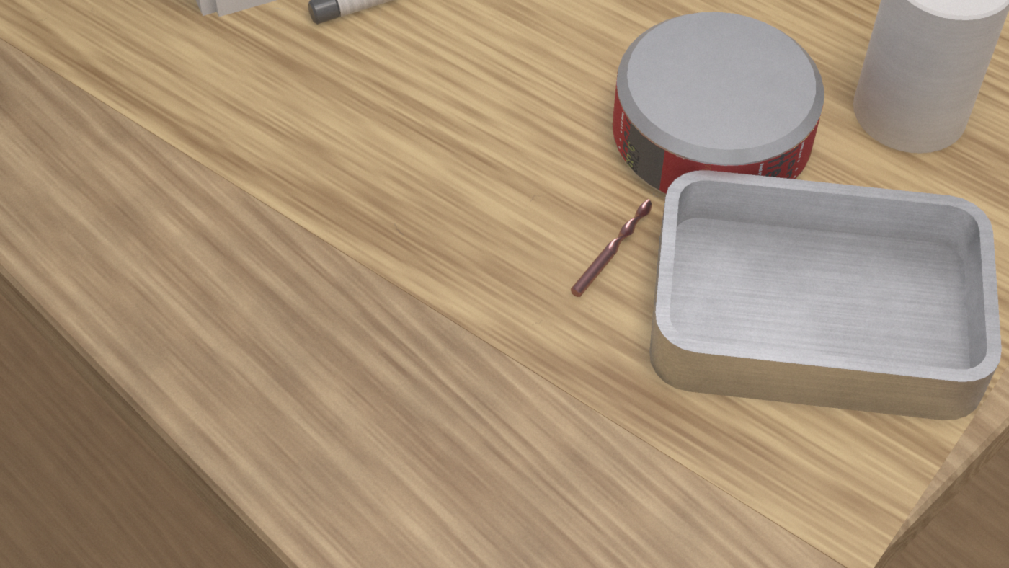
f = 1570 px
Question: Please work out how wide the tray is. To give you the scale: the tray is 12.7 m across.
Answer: That 12.7 m doesn't fit this picture. I'd estimate 12.7 cm.

